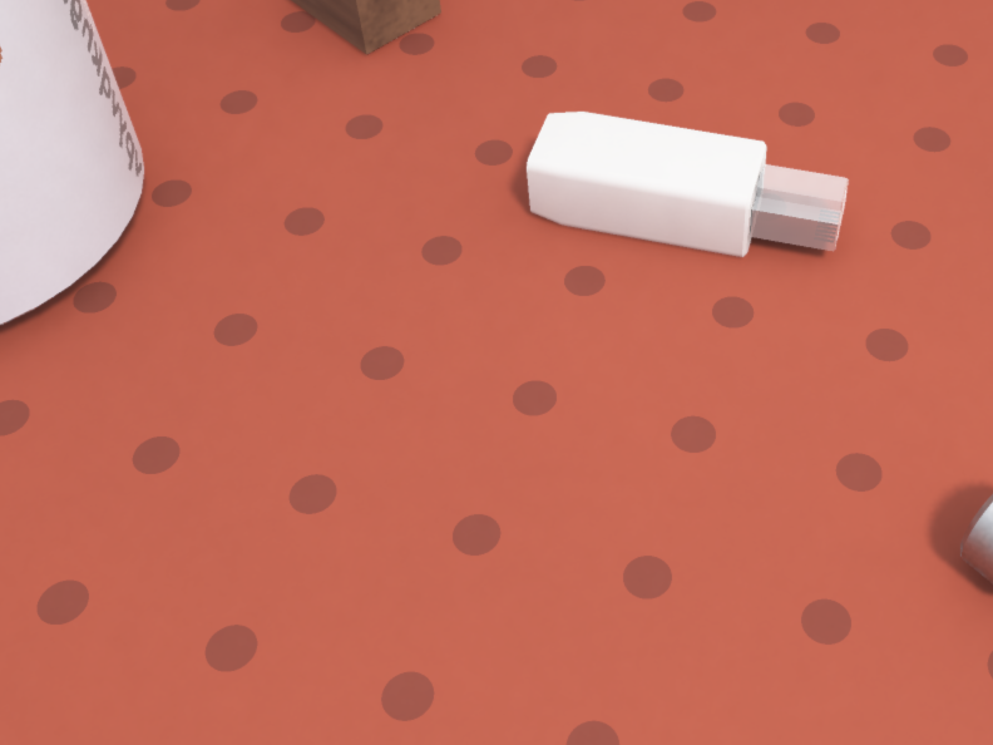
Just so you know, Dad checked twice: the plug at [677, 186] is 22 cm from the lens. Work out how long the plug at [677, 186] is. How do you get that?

Distance ≈ 22.0 cm (from the question)
Endpoints: (528, 159), (841, 215)
Apparent span = √((841 − 528)² + (215 − 159)²) = 318 px
Focal length ≈ 1380 px
Real span = distance × apparent span / focal length = 22.0 × 318 / 1380 = 5.1 cm
